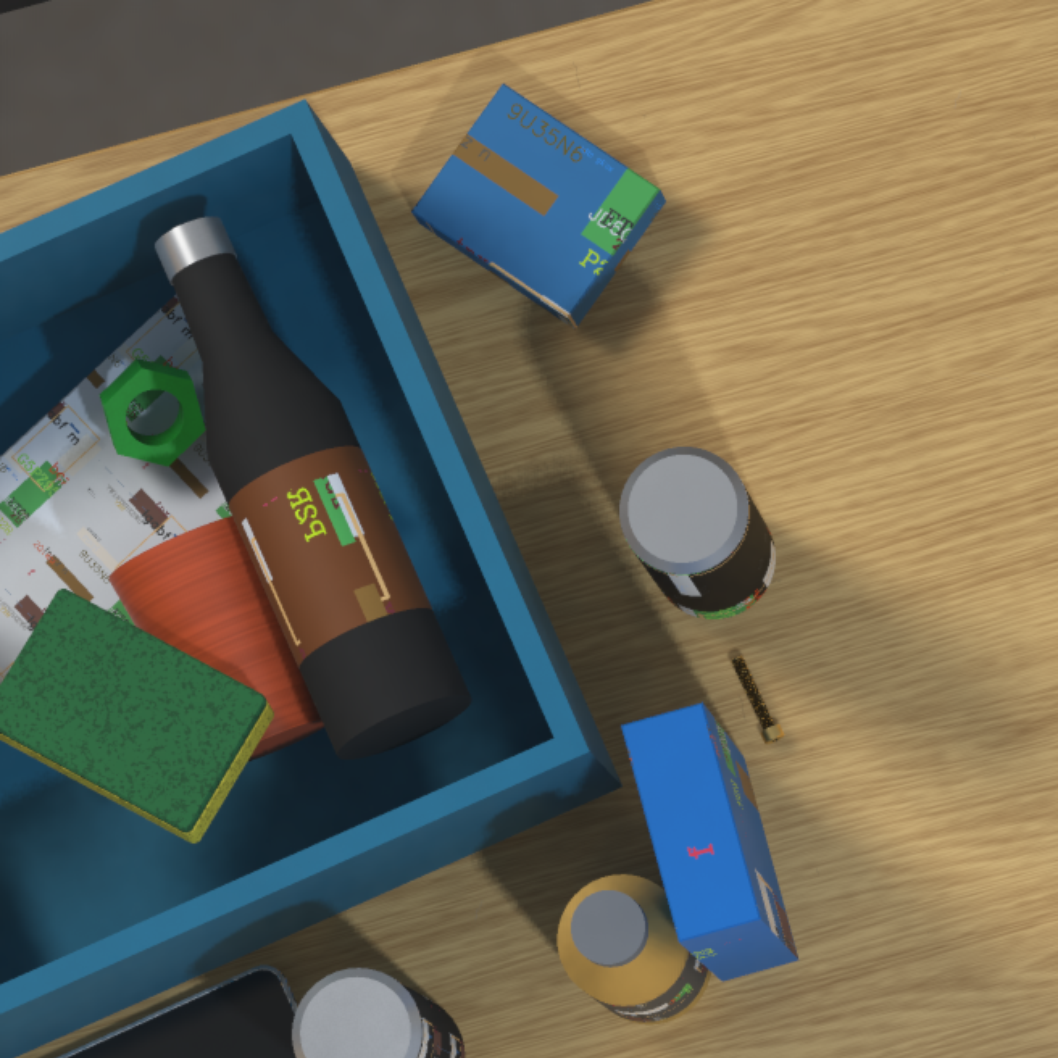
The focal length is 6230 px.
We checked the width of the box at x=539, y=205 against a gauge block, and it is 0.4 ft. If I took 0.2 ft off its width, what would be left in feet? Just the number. 0.2
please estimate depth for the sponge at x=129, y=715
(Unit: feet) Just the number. 11.8
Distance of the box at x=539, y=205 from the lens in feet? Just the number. 12.3
